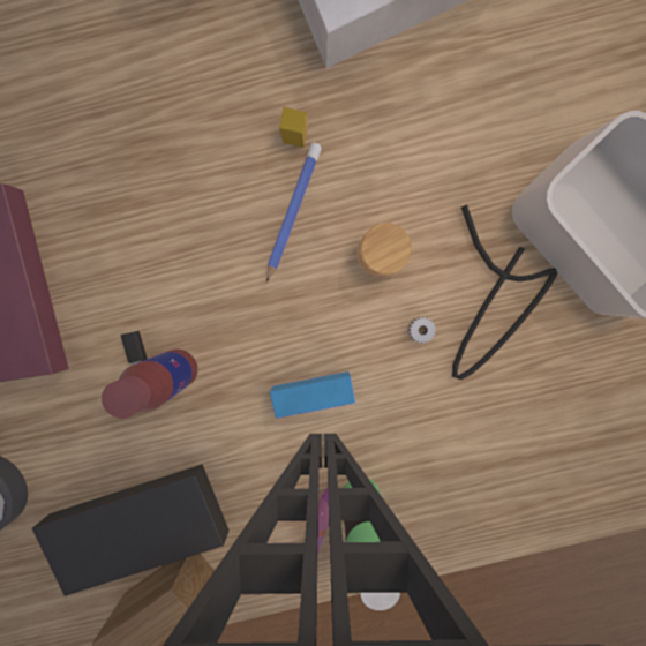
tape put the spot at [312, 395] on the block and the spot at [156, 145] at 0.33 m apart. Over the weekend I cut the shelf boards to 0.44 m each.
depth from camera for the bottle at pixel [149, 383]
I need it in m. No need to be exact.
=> approx. 0.27 m
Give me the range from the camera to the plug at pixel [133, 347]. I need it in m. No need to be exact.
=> approx. 0.34 m
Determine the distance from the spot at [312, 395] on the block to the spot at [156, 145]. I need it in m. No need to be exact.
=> 0.33 m
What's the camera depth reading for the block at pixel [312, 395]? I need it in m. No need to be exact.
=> approx. 0.34 m
